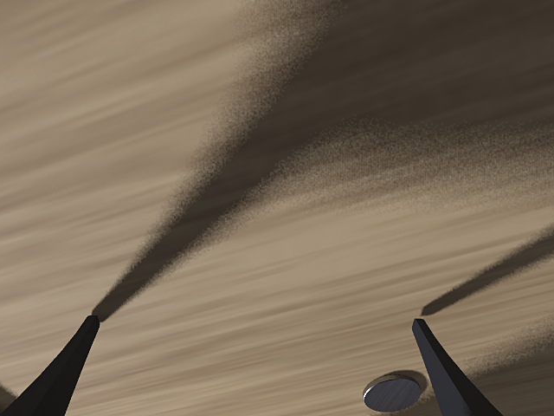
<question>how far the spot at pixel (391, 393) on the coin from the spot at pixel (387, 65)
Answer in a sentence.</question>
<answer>Between the spot at pixel (391, 393) on the coin and the spot at pixel (387, 65), the distance is 112 millimeters.</answer>
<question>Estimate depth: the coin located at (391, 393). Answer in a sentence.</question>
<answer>The coin located at (391, 393) has a depth from the camera of 133 millimeters.</answer>
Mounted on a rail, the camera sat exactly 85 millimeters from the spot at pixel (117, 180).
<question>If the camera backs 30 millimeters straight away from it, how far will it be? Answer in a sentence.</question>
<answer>That would be 115 millimeters.</answer>
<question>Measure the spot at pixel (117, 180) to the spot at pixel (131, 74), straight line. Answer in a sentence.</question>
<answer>The Euclidean distance from the spot at pixel (117, 180) to the spot at pixel (131, 74) measures 25 millimeters.</answer>
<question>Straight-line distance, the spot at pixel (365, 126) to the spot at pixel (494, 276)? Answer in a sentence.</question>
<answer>Measured point to point, the spot at pixel (365, 126) and the spot at pixel (494, 276) are 62 millimeters apart.</answer>
